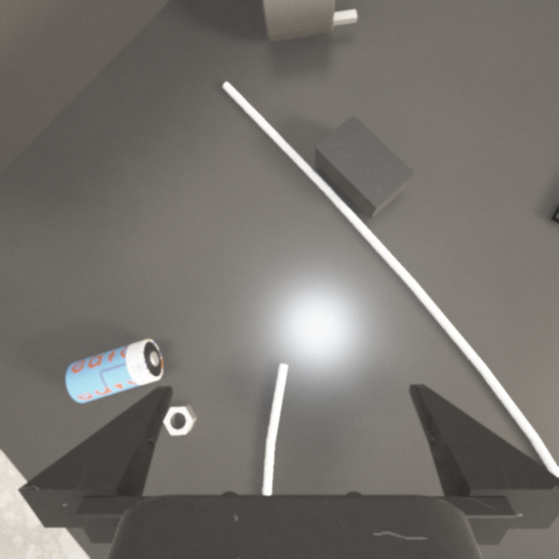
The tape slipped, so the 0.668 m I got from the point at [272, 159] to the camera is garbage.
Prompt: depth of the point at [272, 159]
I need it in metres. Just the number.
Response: 0.253

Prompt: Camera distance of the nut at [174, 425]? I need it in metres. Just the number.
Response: 0.228

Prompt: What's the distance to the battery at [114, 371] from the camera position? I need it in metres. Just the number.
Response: 0.215

